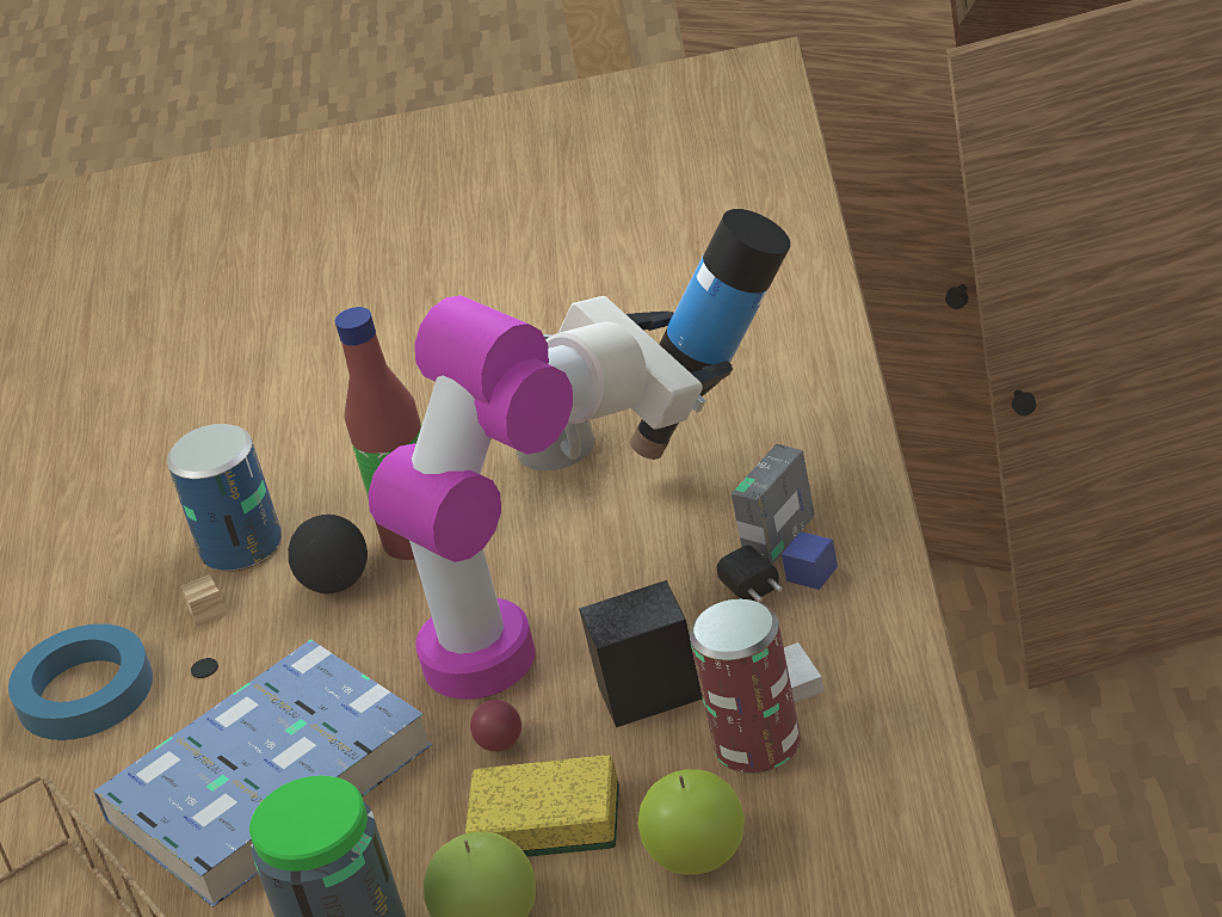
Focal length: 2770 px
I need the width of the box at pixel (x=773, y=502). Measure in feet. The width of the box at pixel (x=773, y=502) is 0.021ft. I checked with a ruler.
Roughly 0.3ft. The 0.021ft figure must have the wrong number or unit.
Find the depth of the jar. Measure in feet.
about 6.1ft
